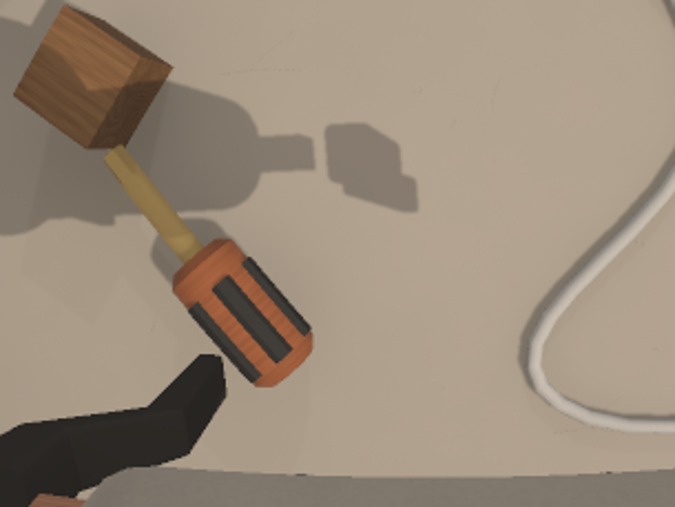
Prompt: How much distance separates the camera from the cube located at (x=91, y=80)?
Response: 18.1 cm.

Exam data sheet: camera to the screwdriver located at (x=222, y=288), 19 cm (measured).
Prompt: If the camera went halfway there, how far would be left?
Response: 9.5 cm.

